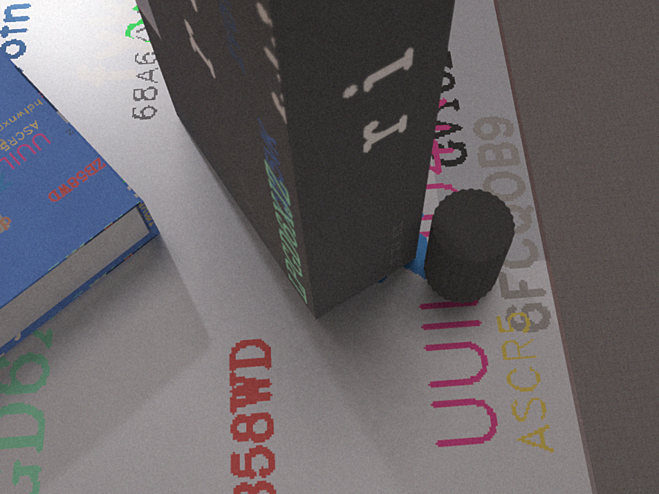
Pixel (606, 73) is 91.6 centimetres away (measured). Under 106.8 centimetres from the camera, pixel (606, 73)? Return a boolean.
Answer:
true
